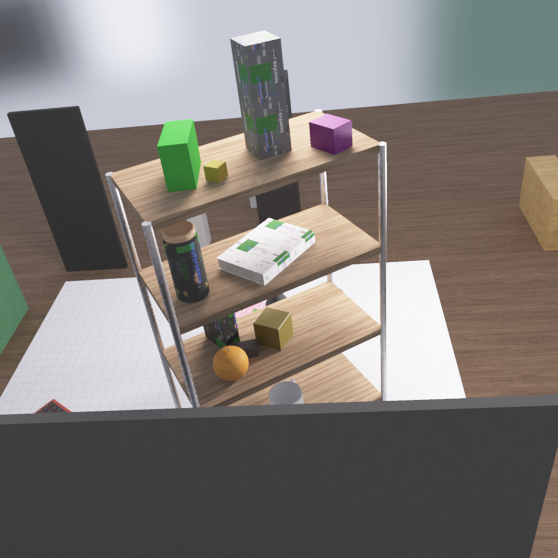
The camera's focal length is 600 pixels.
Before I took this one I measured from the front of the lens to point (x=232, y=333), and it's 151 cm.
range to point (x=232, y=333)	151 cm
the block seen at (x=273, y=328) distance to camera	148 cm
